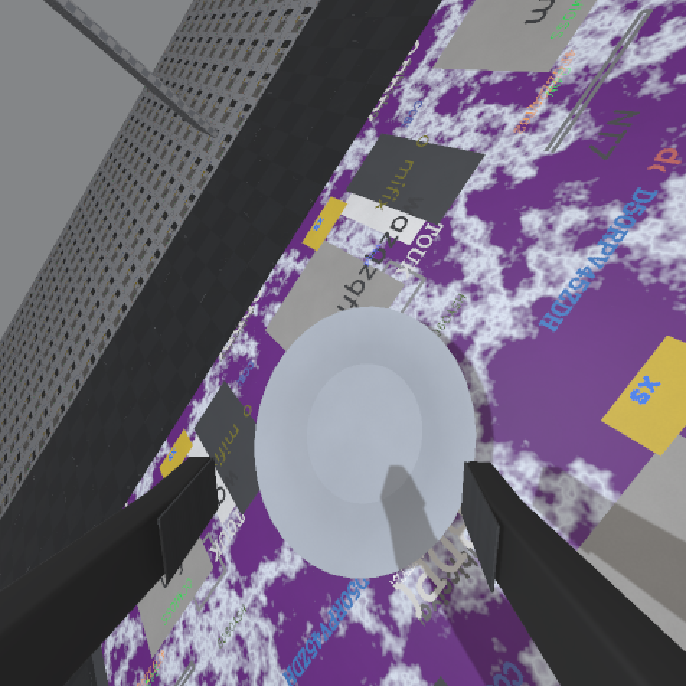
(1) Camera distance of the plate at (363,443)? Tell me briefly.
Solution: I'd say 8 inches.
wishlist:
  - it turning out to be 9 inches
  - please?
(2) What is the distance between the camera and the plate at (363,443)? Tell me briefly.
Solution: 8 inches or so.
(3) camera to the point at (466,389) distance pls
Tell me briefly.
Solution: About 6 inches.
